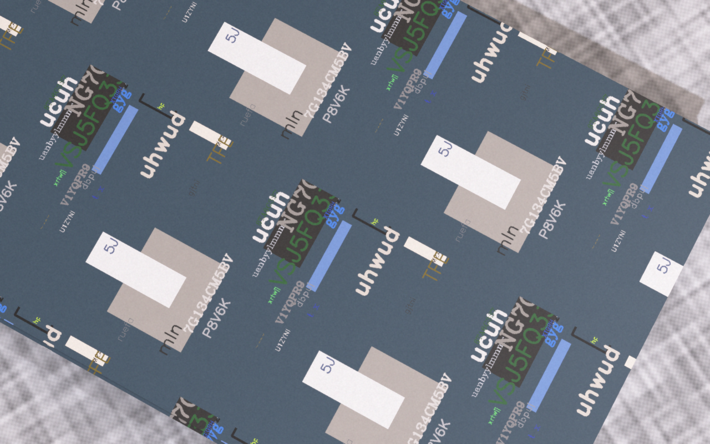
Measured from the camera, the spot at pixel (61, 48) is 27.6 cm away.
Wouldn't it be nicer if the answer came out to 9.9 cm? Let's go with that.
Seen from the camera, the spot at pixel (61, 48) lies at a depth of 27.6 cm.
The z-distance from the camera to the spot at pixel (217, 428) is 26.4 cm.
